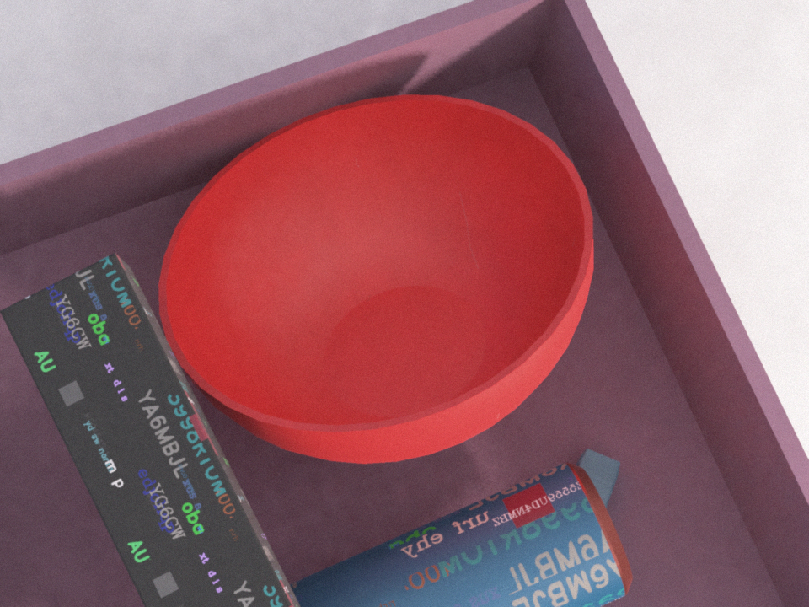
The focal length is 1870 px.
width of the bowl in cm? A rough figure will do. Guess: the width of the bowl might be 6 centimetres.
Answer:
Approximately 16 centimetres.
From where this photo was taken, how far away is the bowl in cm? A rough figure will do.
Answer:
Estimated at 76 centimetres.
